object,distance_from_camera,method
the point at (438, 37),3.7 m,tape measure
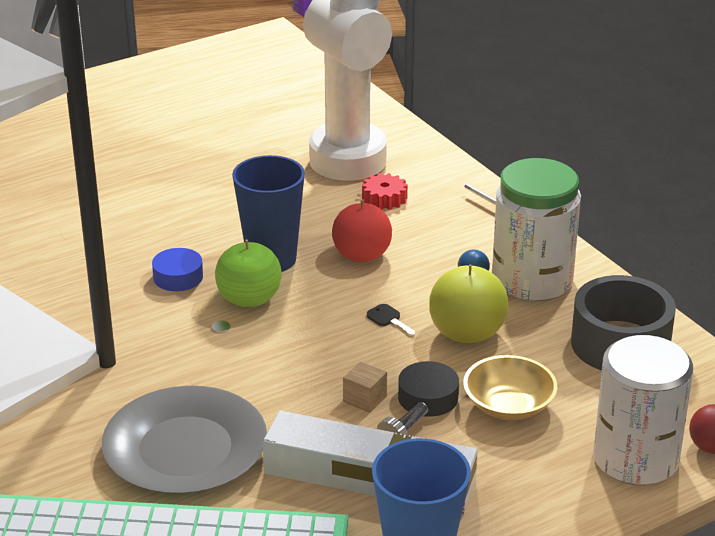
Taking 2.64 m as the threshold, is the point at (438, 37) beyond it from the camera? yes
